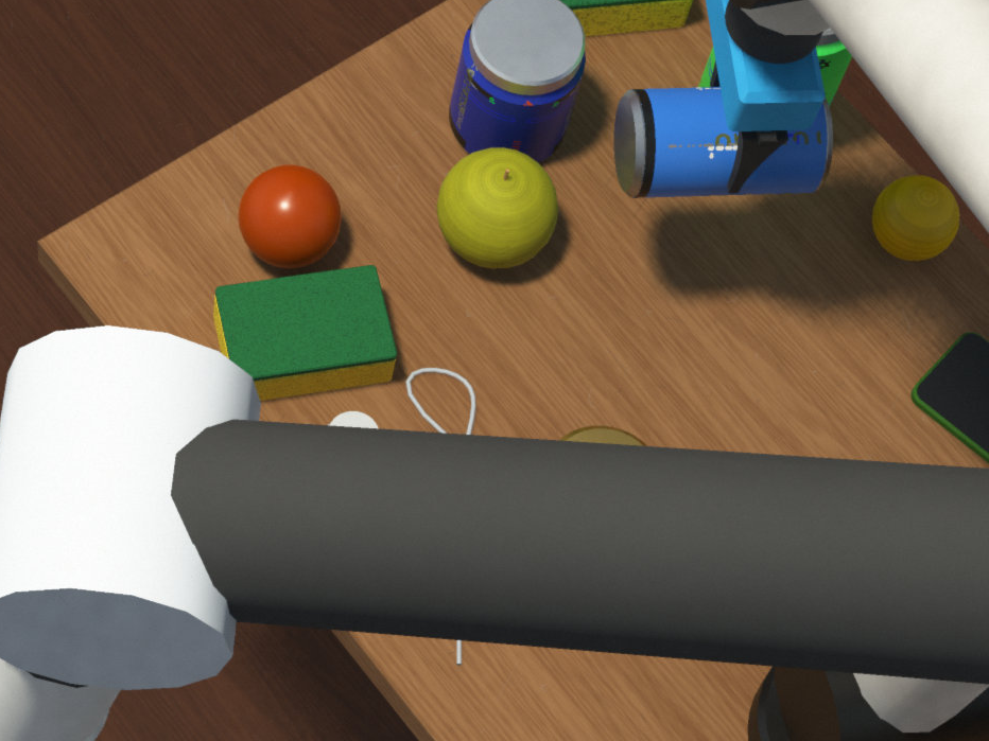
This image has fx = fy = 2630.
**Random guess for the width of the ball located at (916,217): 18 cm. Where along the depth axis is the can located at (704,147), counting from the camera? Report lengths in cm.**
158 cm

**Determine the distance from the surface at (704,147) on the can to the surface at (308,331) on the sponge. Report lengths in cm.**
27 cm

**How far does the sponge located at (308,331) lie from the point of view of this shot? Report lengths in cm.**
166 cm

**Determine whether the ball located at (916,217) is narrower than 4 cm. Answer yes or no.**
No

